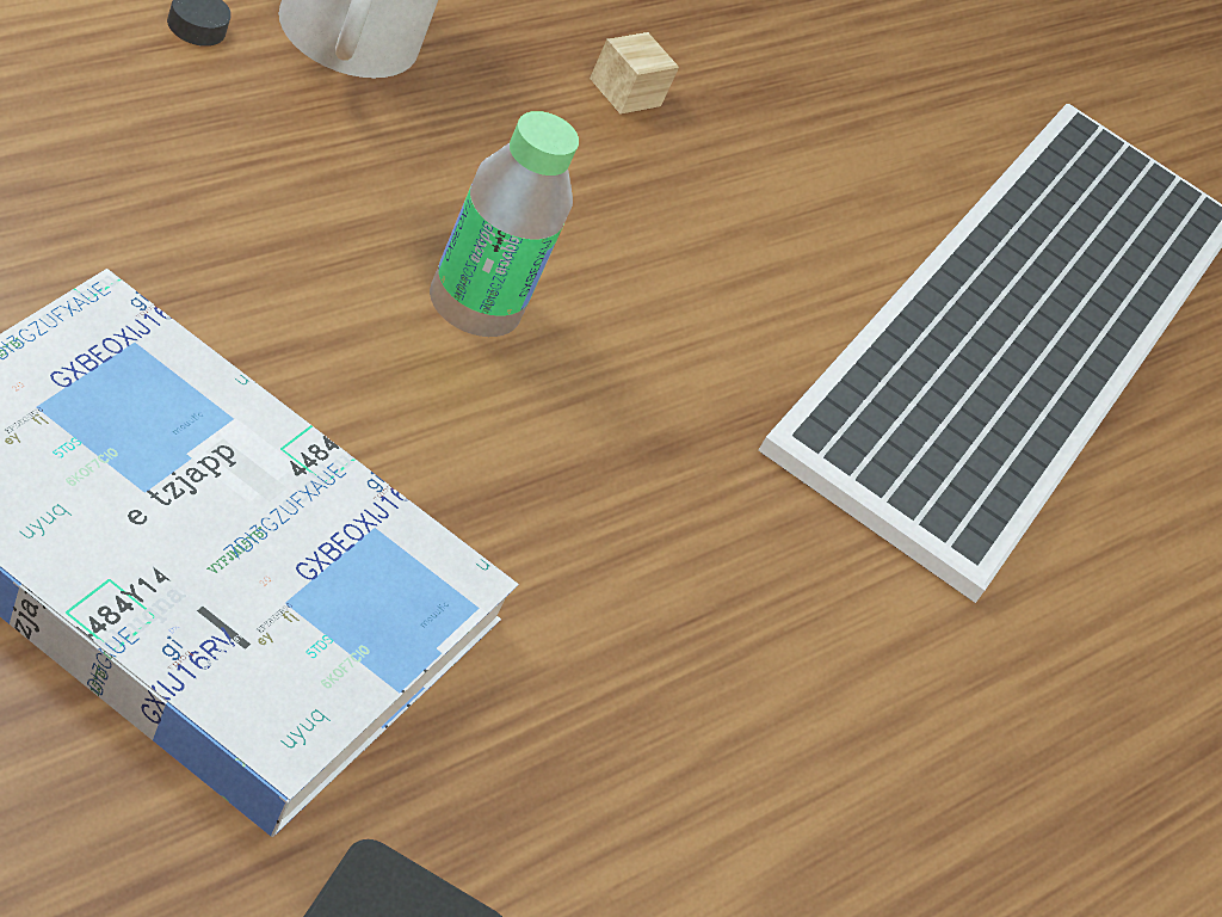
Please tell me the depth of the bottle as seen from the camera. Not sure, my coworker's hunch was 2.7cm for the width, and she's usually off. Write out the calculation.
Real size ~ 4.7 cm
Edge pixels: (464, 203), (555, 243)
Size in pixels = sqrt((555 - 464)**2 + (243 - 203)**2) = 99 px
Focal length ~ 2310 px
Distance = focal length * real size / size in pixels = 2310 * 4.7 / 99 = 109.7 cm
